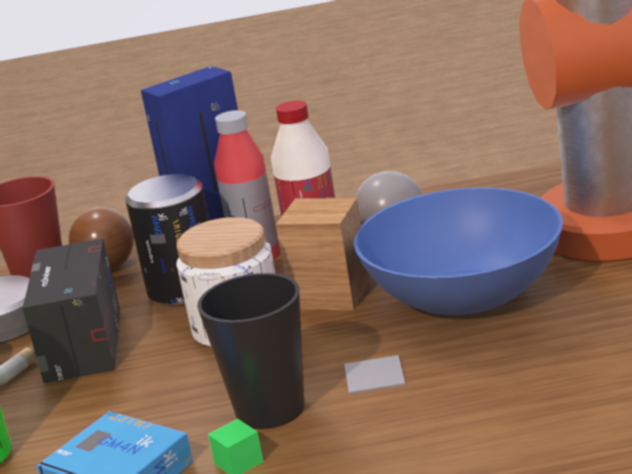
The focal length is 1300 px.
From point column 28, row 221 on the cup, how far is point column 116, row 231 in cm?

8.7

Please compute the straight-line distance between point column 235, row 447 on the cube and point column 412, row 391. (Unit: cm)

16.2

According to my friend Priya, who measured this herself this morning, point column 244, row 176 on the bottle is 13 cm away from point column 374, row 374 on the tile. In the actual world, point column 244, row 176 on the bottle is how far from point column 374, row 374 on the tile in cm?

13

